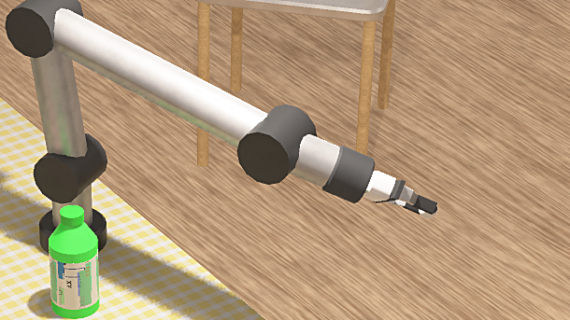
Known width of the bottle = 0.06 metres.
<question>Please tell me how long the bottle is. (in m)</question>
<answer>0.15</answer>
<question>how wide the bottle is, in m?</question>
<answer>0.06</answer>
